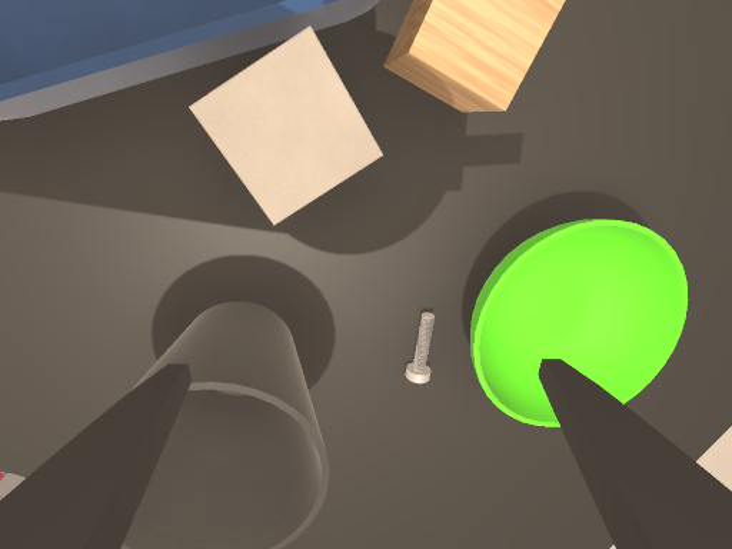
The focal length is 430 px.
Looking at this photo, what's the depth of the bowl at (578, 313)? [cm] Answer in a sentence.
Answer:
That's 28cm.
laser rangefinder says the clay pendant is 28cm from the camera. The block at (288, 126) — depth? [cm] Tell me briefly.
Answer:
Around 16.8cm.
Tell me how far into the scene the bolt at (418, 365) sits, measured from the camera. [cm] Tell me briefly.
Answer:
26.6cm or so.
